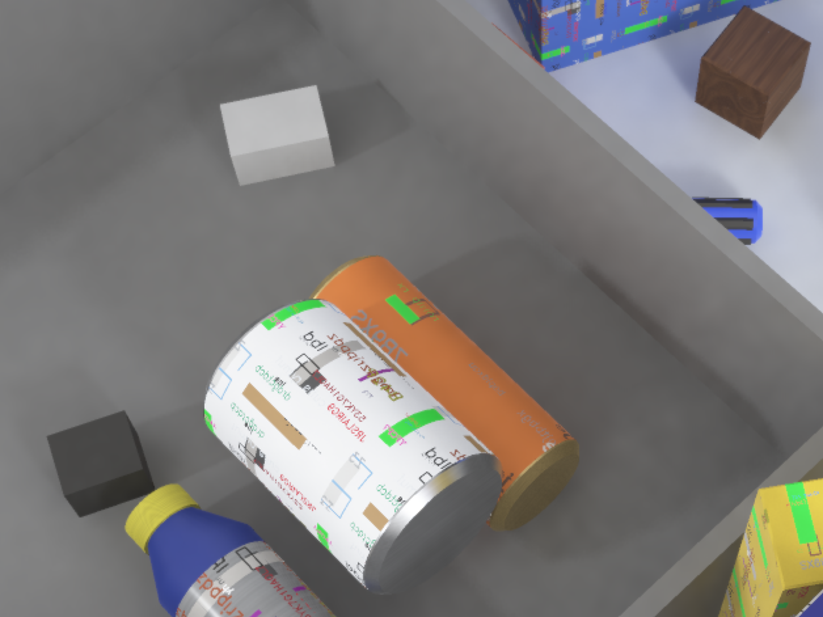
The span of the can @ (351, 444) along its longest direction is 0.126 metres.
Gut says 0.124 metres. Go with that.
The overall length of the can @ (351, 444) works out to 0.126 metres.
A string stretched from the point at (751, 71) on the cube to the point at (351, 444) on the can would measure 0.292 metres.
